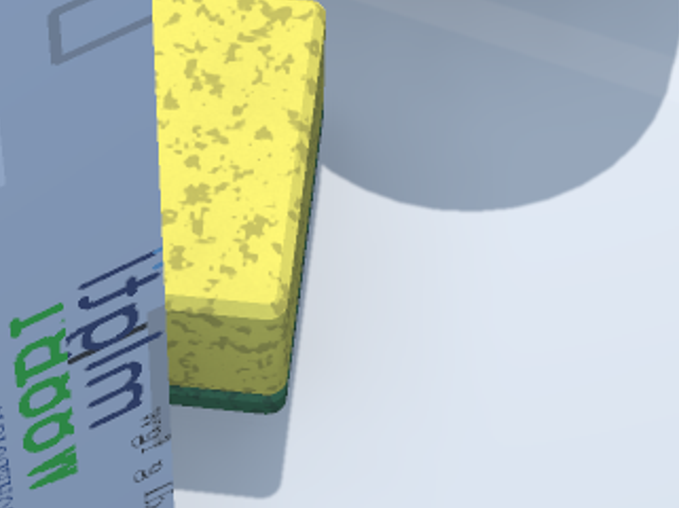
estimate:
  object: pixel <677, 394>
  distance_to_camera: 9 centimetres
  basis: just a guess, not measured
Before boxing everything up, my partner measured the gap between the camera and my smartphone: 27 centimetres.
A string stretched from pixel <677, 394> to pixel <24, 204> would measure 21 centimetres.
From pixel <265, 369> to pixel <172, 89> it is 5 centimetres.
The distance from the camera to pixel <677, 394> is 64 centimetres.
